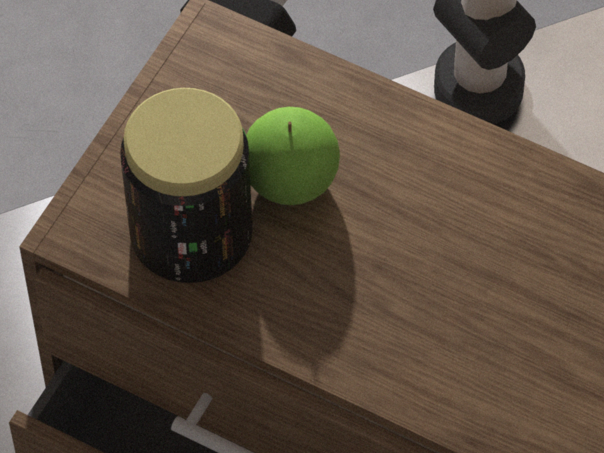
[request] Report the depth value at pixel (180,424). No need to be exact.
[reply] Roughly 2 meters
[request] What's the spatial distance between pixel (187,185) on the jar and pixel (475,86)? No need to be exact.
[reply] Roughly 0.9 meters
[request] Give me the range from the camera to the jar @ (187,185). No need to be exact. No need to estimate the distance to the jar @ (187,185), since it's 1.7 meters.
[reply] 1.7 meters
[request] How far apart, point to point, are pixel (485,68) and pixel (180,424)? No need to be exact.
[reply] Roughly 0.8 meters
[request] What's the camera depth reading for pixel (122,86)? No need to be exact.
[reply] Roughly 3.5 meters
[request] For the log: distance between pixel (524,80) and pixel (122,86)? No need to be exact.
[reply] Roughly 1 meter
